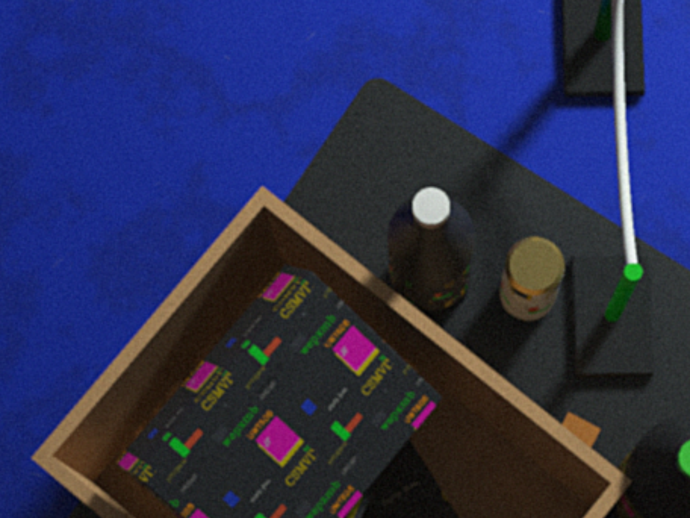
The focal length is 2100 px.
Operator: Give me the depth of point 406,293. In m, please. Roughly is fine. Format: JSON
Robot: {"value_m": 1.9}
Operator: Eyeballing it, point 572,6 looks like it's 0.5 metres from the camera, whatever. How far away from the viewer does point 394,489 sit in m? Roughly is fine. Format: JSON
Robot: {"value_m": 1.9}
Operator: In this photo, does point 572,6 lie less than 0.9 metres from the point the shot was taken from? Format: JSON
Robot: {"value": false}
